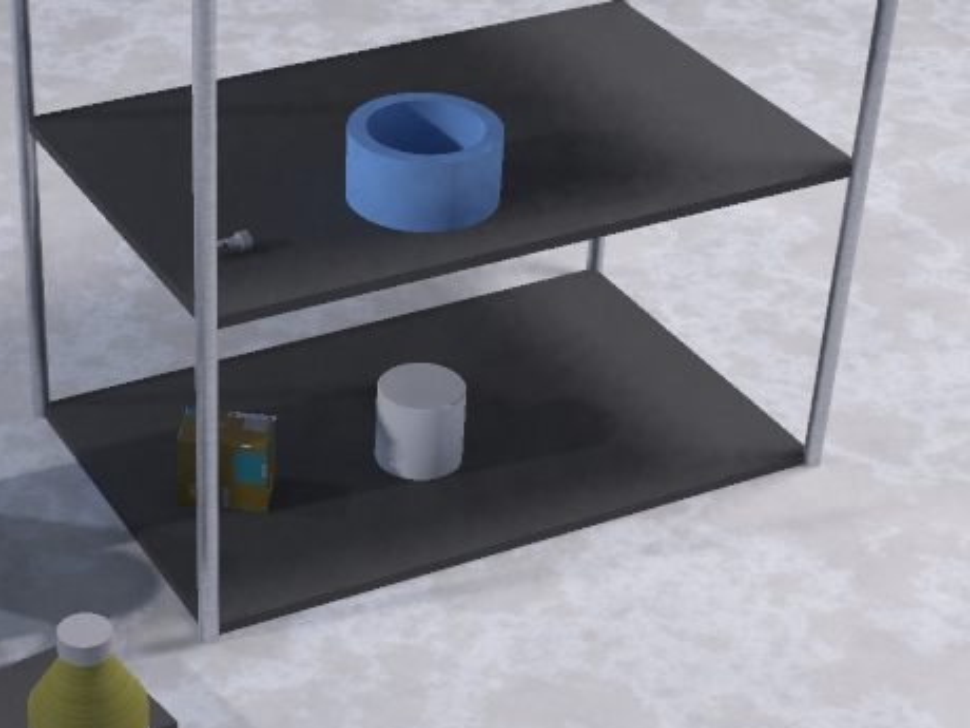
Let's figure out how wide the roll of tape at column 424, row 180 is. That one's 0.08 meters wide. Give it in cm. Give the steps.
True size ~ 8.0 cm, as given
So the width is 8.0 cm.
